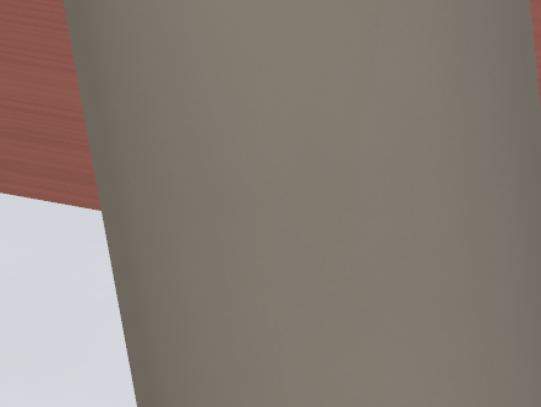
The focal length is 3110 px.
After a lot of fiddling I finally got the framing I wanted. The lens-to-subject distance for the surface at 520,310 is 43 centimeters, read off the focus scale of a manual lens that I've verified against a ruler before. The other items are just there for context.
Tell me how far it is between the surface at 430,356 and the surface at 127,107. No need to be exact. around 5 centimeters
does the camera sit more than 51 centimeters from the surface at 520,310 no
